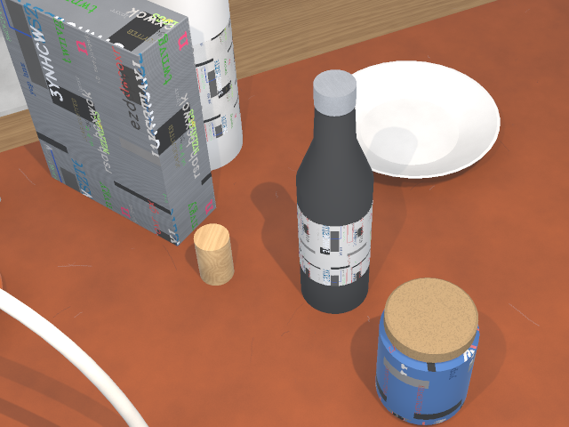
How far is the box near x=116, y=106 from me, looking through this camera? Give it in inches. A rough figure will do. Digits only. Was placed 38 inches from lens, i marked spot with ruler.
38
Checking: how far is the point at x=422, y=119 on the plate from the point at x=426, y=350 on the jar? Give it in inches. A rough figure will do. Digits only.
19
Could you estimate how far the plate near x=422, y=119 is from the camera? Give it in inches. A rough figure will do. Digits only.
48
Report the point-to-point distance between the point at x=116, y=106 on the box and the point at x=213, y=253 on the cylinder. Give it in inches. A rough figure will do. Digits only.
8
